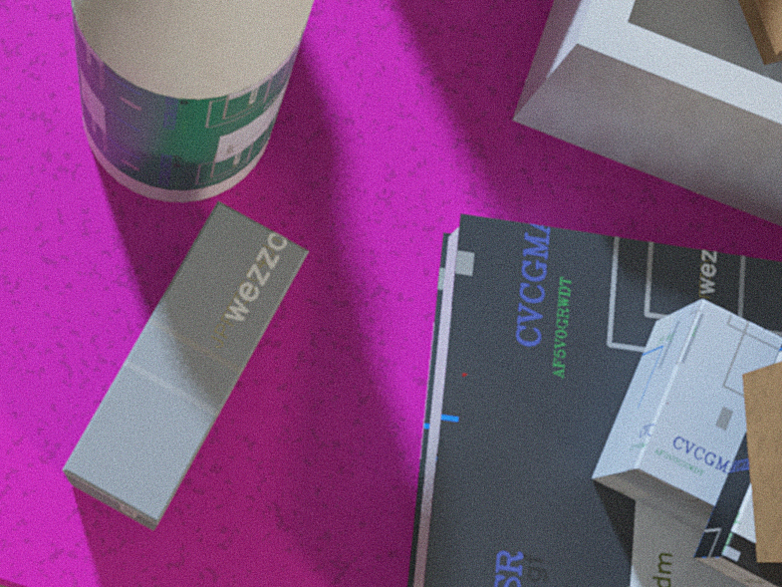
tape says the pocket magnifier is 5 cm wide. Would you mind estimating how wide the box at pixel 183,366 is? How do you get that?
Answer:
Distance ≈ 40.9 cm
Opposite edges: (137, 338), (230, 390)
Size in the image = √((230 - 137)² + (390 - 338)²) = 107 px
Focal length ≈ 1430 px
True size = distance · size in the image / focal length = 40.9 · 107 / 1430 = 3.1 cm
